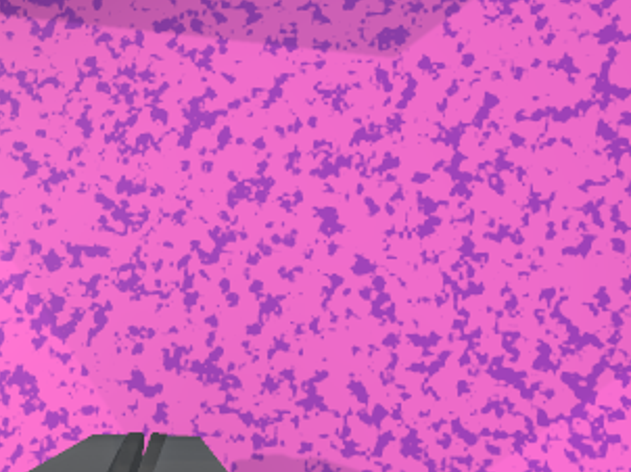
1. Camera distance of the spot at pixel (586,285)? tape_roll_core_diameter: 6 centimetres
Approximately 15 centimetres.
